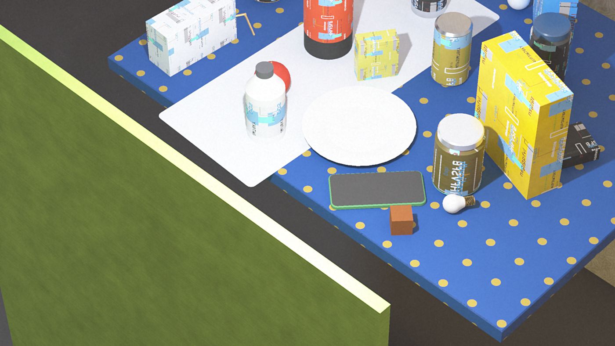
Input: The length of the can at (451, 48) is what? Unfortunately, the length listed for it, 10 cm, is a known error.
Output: Roughly 13 cm.
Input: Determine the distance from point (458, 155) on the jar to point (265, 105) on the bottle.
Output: Roughly 34 cm in a straight line.
